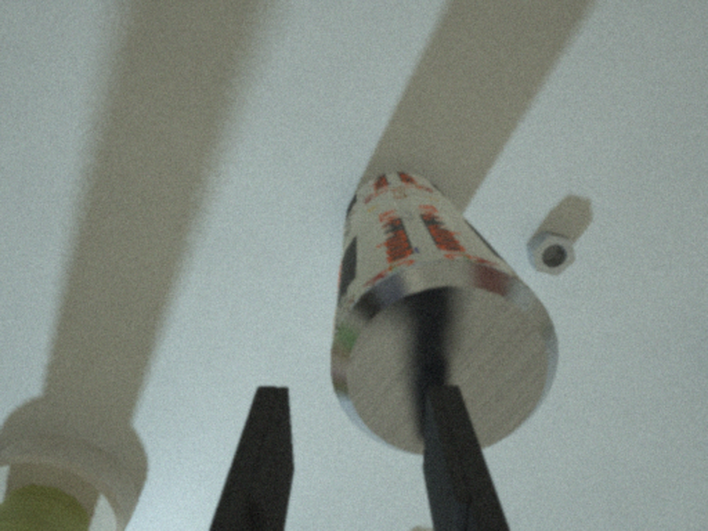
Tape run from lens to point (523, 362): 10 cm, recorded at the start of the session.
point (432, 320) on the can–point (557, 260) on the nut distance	16 cm
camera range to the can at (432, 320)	10 cm
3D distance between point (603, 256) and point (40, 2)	29 cm
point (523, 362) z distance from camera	10 cm
